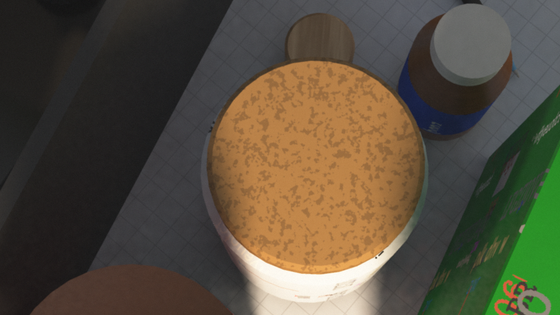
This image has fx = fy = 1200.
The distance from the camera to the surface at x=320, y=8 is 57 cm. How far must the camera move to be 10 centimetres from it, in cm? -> 47
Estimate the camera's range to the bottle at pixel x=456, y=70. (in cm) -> 46.4
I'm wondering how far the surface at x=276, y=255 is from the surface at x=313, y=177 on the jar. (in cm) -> 3
